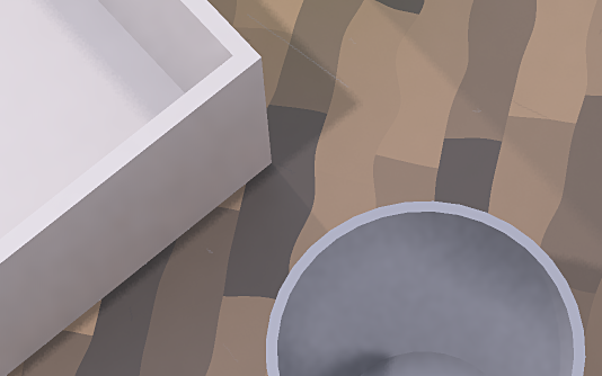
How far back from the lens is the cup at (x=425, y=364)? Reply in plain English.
The camera is 92.5cm from the cup at (x=425, y=364).

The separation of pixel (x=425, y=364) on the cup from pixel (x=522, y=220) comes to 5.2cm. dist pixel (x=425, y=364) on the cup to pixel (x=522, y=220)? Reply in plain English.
Based on your figure, 5.2cm.

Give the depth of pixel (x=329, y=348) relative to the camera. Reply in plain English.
85.6cm.

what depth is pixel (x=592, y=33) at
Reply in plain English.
The depth is 92.4cm.

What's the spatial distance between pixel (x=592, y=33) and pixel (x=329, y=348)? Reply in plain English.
It comes to 13.4cm.

